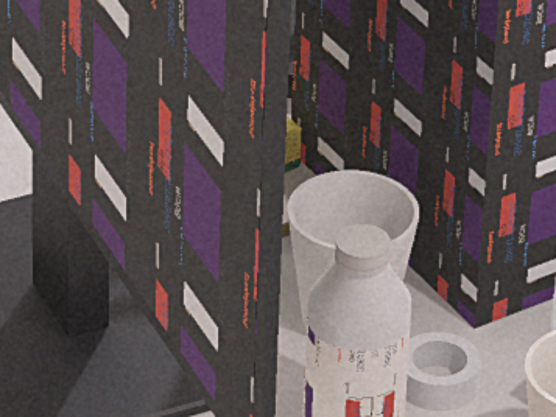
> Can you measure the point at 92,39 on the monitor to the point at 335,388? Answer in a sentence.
The vector from the point at 92,39 on the monitor to the point at 335,388 has a length of 0.25 m.
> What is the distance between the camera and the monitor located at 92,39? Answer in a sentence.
The monitor located at 92,39 has a depth from the camera of 2.24 m.
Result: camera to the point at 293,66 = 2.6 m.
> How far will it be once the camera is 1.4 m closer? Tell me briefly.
That comes to 1.2 m.
